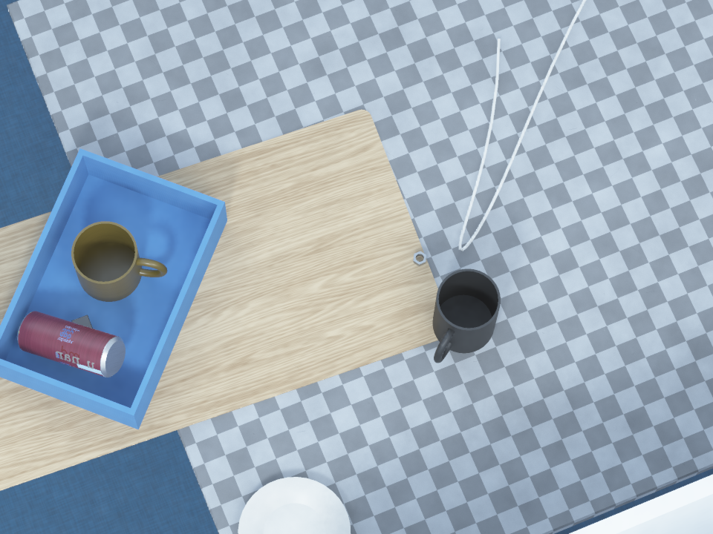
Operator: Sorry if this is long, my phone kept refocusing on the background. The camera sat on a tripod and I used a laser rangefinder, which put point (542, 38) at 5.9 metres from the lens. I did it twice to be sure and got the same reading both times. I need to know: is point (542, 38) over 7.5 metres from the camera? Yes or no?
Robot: no
